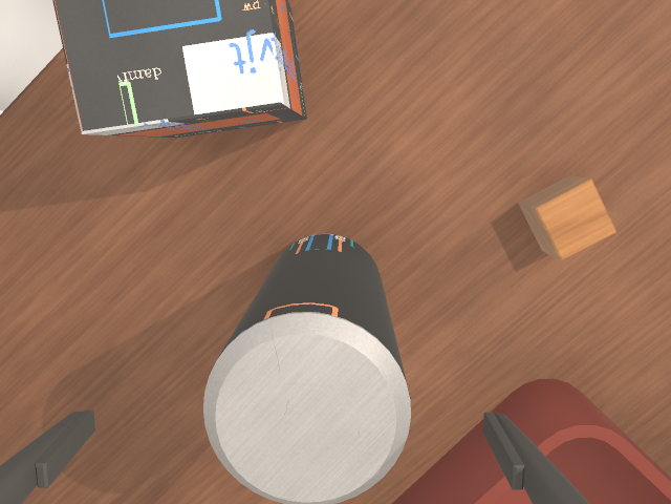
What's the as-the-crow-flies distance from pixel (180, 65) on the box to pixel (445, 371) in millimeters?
189 mm.

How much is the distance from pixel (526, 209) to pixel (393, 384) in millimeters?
143 mm.

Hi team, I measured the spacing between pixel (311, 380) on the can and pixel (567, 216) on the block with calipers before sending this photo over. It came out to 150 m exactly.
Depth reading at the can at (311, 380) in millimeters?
139 mm.

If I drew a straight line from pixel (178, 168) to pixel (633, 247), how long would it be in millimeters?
215 mm.

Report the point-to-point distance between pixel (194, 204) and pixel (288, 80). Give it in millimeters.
98 mm.

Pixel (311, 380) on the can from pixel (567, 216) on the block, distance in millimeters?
150 m can't be right. It looks like about 150 mm.

